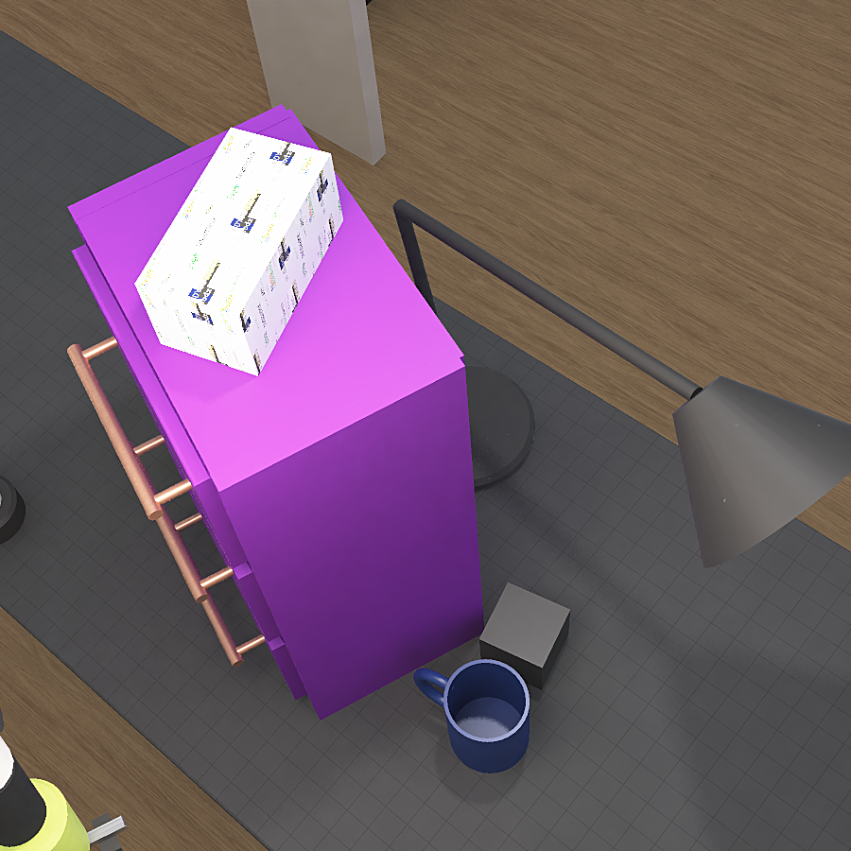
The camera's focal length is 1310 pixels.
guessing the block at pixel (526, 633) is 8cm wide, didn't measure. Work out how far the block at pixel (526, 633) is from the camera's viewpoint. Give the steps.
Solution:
True size ~ 6.4 cm
Endpoints: (490, 618), (559, 651)
Apparent size = sqrt((559 - 490)**2 + (651 - 618)**2) = 76 px
Distance = focal length * true size / apparent size = 1310 * 6.4 / 76 = 110.3 cm
